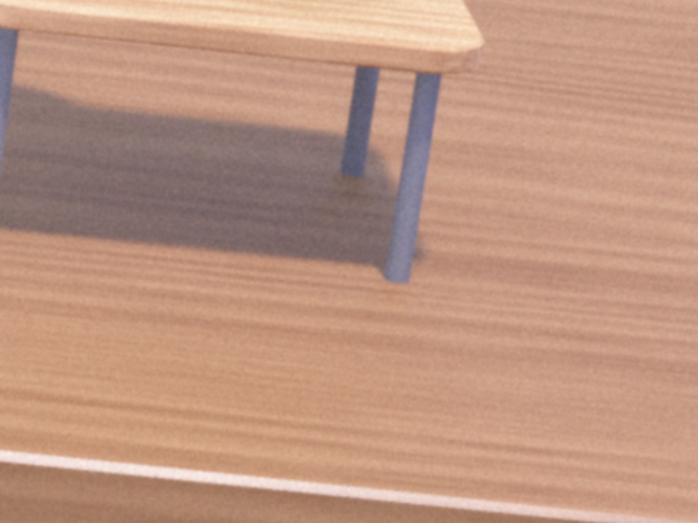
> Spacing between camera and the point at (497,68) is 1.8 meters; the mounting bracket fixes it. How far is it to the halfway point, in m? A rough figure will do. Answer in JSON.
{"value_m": 0.9}
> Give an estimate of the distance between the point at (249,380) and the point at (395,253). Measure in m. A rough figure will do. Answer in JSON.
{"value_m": 0.1}
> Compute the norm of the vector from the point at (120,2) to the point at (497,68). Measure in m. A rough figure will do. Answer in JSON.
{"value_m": 0.3}
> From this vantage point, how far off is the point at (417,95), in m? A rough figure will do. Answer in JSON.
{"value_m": 1.5}
